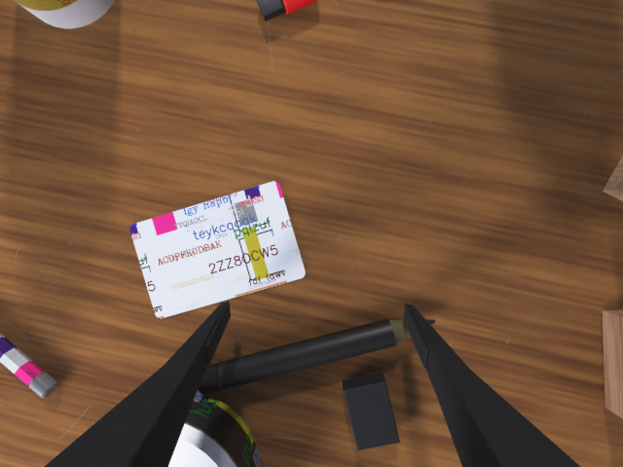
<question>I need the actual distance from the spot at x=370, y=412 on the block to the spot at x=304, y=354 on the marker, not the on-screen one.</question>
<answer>About 4.4 centimeters.</answer>
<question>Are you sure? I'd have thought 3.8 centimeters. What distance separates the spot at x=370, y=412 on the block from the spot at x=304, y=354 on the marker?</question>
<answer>Roughly 4.4 centimeters.</answer>
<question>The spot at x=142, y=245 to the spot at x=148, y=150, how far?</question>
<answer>The distance is about 5.2 centimeters.</answer>
